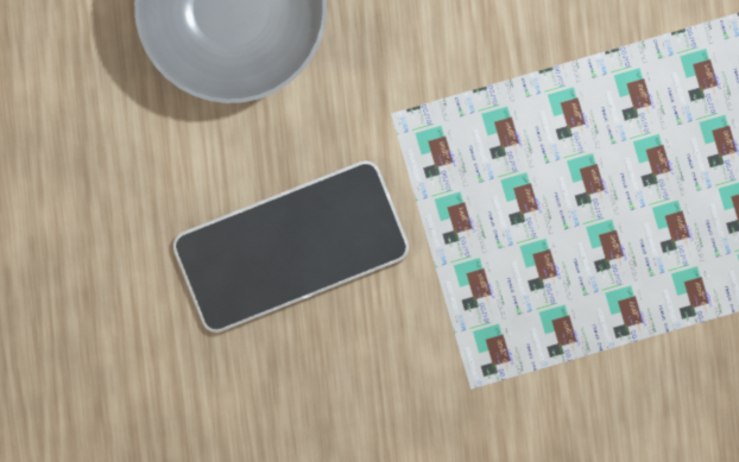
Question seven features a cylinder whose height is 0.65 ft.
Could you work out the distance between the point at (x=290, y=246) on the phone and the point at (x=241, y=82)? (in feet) 0.4
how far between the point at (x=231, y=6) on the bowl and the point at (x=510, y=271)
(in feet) 0.9
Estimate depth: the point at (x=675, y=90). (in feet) 14.8
